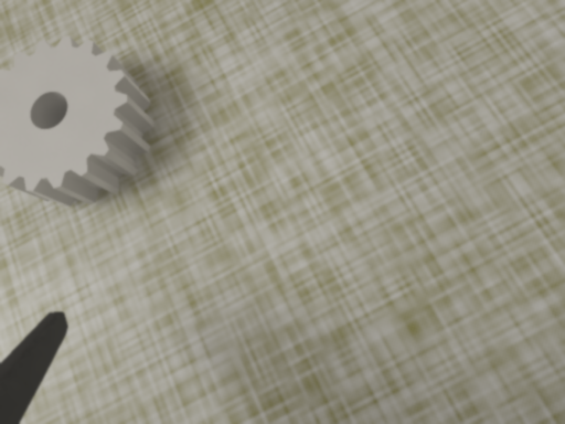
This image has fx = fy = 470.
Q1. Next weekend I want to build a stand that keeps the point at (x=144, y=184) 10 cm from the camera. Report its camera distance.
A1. Approx. 12.8 cm

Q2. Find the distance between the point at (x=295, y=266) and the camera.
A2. Approx. 11.5 cm

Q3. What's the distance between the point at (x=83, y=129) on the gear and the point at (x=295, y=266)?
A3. Approx. 6.3 cm

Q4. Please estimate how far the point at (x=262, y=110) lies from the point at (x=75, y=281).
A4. Approx. 6.7 cm

